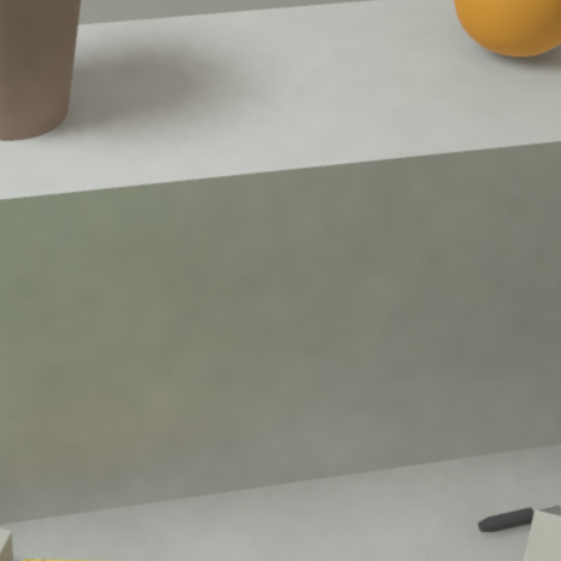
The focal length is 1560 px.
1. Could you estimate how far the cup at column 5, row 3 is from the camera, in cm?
The distance from the camera to the cup at column 5, row 3 is 71.8 centimeters.
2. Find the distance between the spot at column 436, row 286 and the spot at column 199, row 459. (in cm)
Taking depth into account, the spot at column 436, row 286 and the spot at column 199, row 459 are 16.7 centimeters apart.
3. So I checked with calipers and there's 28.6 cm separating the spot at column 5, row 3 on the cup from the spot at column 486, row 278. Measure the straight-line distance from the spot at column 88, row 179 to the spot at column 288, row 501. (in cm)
The 3D distance between the spot at column 88, row 179 and the spot at column 288, row 501 comes to 23.6 centimeters.
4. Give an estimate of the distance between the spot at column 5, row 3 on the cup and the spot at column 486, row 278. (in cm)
Straight-line distance, the spot at column 5, row 3 on the cup to the spot at column 486, row 278: 28.6 centimeters.
